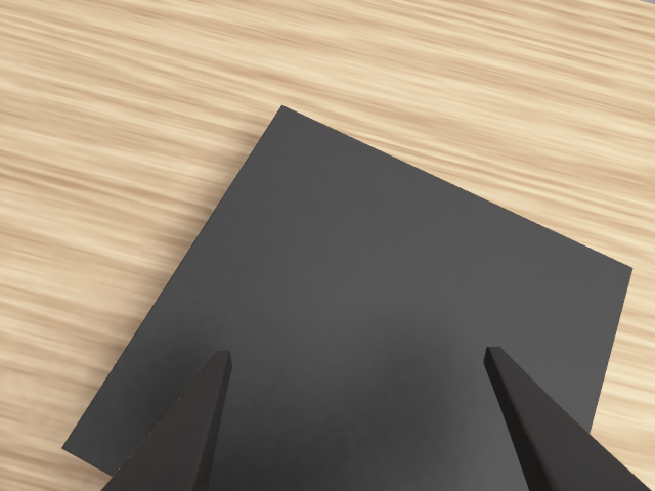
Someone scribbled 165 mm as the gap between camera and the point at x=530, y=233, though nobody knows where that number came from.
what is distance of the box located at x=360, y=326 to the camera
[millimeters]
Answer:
around 204 mm
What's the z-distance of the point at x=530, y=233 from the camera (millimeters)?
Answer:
around 226 mm
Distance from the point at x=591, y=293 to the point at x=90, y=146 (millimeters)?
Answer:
around 274 mm
